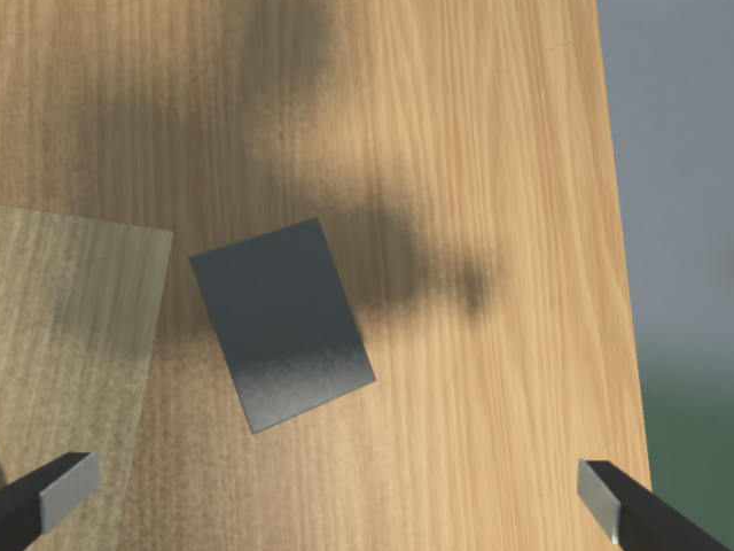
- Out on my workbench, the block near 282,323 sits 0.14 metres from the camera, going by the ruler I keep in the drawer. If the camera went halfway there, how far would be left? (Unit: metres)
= 0.07
